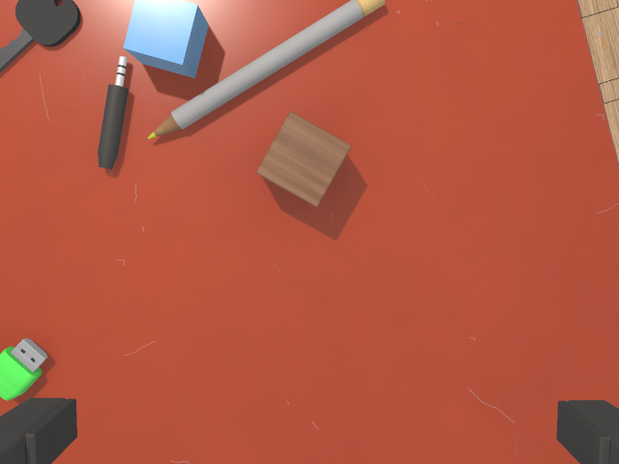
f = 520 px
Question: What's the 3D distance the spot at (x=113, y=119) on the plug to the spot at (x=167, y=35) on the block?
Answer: ~4.7 centimeters

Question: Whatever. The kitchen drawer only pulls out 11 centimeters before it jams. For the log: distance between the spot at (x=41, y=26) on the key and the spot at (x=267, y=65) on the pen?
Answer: ~10.6 centimeters

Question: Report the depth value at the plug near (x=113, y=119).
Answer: ~23.5 centimeters

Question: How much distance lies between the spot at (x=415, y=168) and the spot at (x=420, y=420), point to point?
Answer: ~12.5 centimeters

